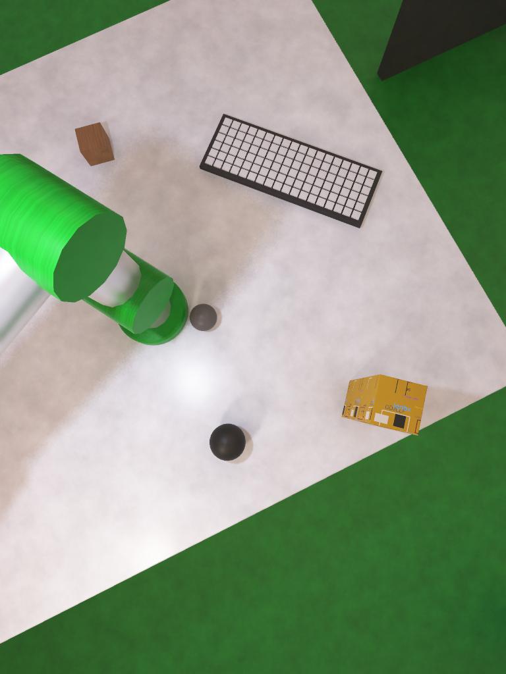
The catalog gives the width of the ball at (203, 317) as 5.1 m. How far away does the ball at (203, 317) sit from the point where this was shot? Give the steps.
5.1 m can't be right, so I'll go by the picture.
Physical span ≈ 5.1 cm
Edge pixels: (190, 317), (217, 317)
Apparent span = 217 - 190 = 27 px
Focal length ≈ 420 px
Depth = focal length · physical span / apparent span = 420 · 5.1 / 27 = 79.3 cm
